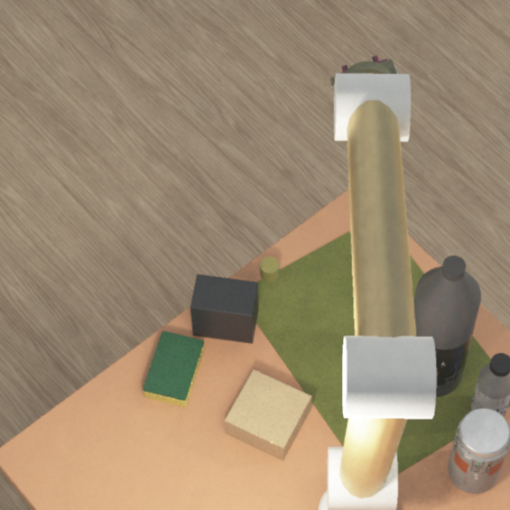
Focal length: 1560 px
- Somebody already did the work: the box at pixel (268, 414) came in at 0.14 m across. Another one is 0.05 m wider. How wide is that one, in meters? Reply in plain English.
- Going by the figure you gave, it's 0.19 m.
